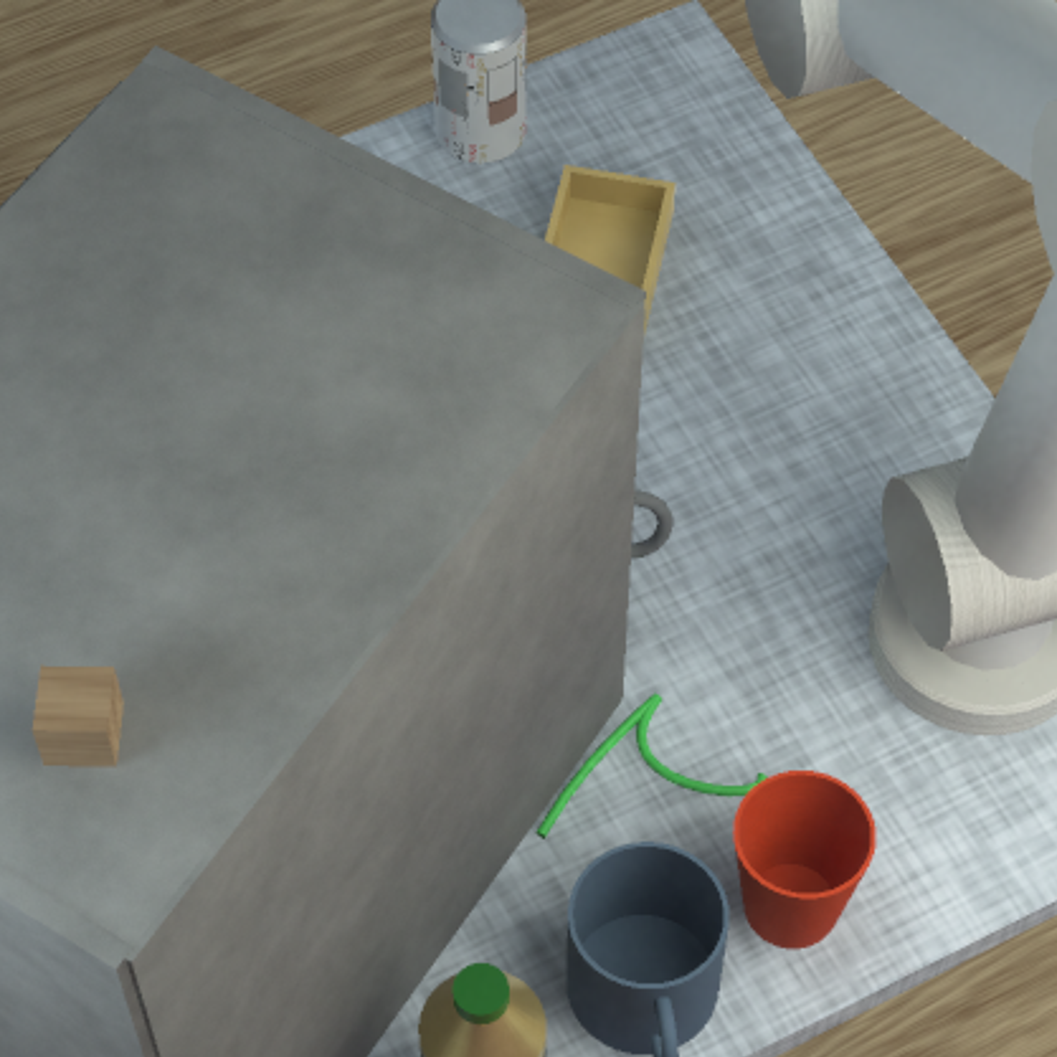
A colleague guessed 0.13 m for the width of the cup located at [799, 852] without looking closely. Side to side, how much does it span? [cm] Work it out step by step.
Depth: about 161.3 cm
Edge pixels: (738, 859), (870, 859)
Size in pixels = 870 - 738 = 132 px
Focal length: about 2720 px
Physical size = depth * size in pixels / focal length = 161.3 * 132 / 2720 = 7.8 cm
